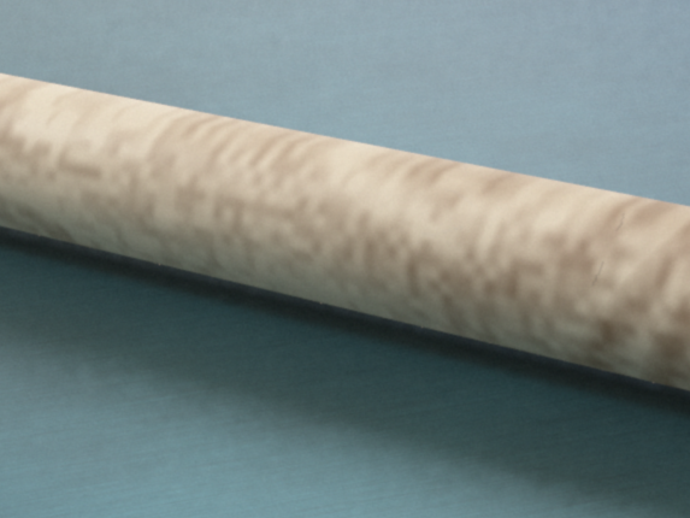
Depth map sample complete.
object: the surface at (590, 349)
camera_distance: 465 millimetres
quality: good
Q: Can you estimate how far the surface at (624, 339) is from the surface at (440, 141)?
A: 183 millimetres
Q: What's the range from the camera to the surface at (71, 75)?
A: 700 millimetres
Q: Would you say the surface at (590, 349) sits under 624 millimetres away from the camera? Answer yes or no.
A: yes
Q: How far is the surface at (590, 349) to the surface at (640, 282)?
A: 19 millimetres
